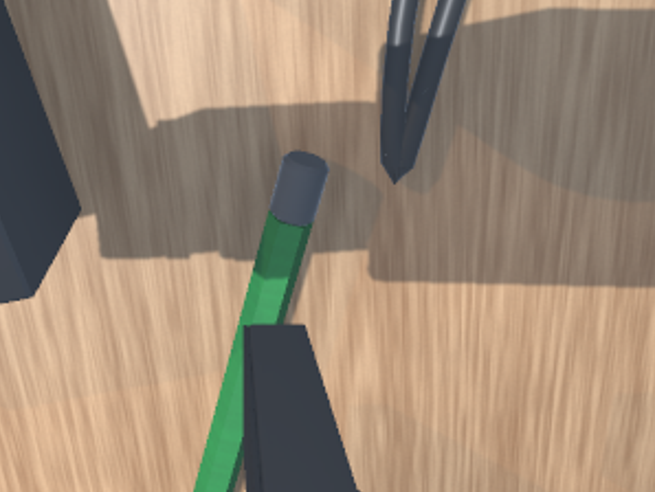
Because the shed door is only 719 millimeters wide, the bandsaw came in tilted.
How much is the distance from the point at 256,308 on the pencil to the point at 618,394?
96 millimeters
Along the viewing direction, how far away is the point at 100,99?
147 millimeters
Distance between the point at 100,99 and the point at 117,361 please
70 millimeters
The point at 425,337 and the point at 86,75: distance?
103 millimeters
